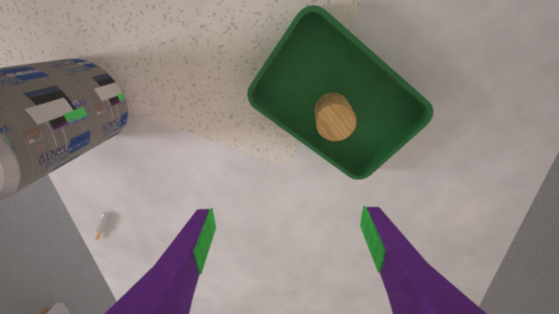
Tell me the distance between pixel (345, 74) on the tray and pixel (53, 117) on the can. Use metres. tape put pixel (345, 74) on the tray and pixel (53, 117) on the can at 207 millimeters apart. 0.207 metres.
